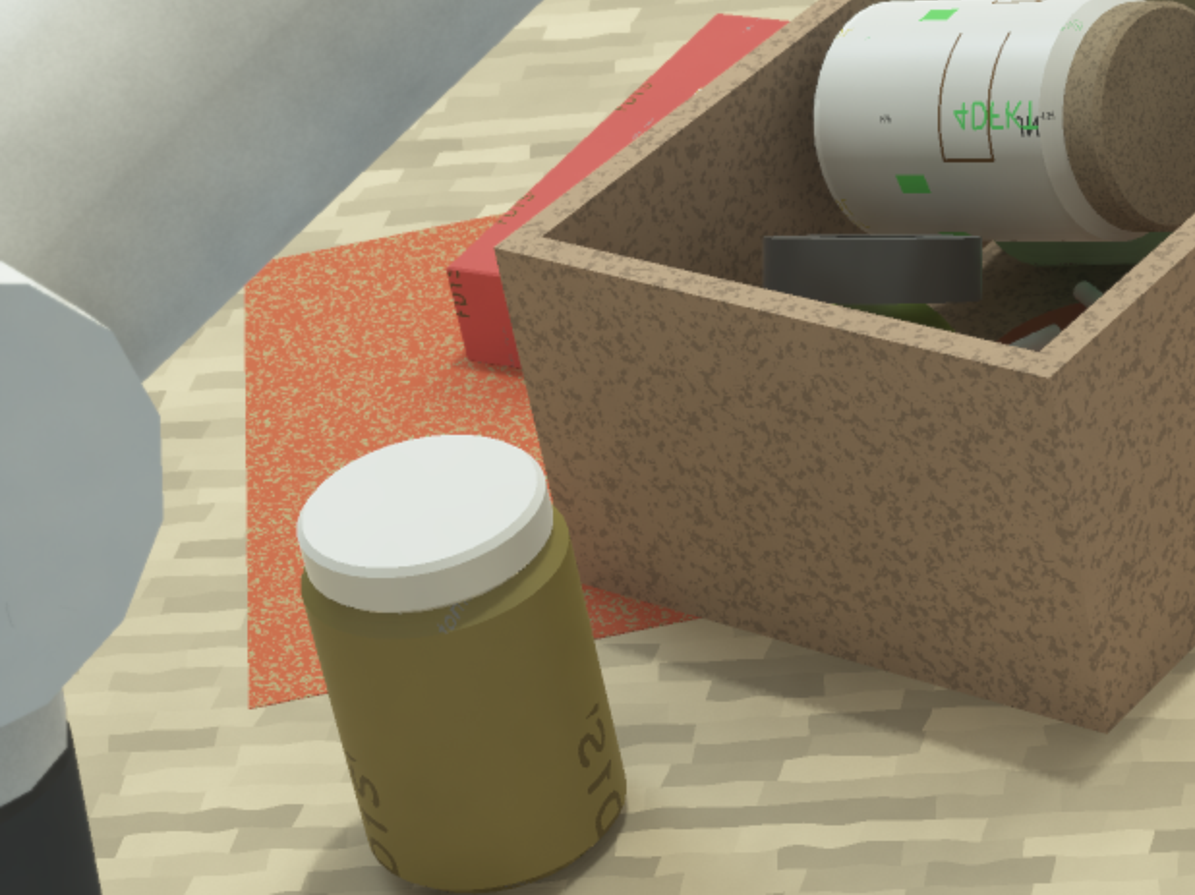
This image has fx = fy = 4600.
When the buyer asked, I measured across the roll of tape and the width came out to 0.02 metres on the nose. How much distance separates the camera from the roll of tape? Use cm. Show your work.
True span: about 2.0 cm (your figure)
Opposite edges: (873, 234), (873, 302)
Apparent span = 302 - 234 = 68 px
Depth = focal length * true span / apparent span = 4600 * 2.0 / 68 = 135.3 cm
